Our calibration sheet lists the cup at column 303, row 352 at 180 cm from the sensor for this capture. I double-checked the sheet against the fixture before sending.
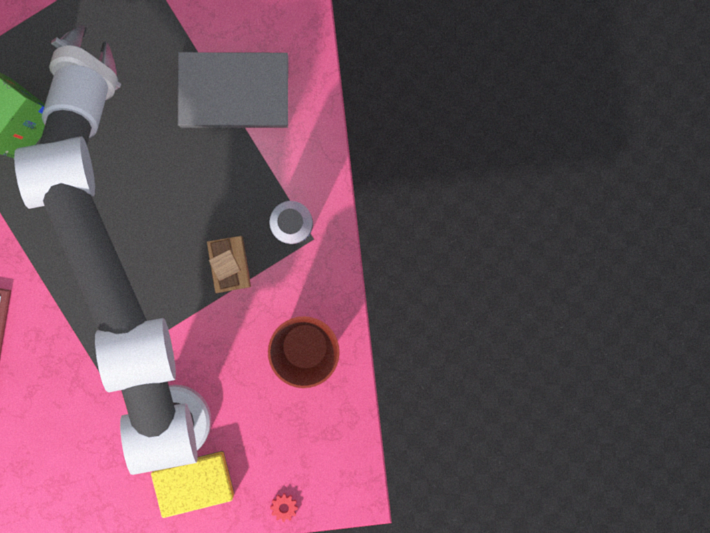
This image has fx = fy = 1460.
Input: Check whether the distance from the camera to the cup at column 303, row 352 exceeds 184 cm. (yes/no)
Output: no
